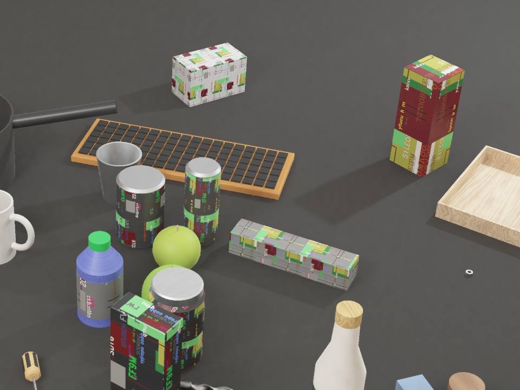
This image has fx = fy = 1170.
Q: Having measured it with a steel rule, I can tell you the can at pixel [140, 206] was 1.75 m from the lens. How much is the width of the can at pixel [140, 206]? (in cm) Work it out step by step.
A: Depth = 175.0 cm (your figure)
Edge pixels: (116, 207), (164, 207)
Size in pixels = 164 - 116 = 48 px
True size = depth * size in pixels / focal length = 175.0 * 48 / 1170 = 7.2 cm
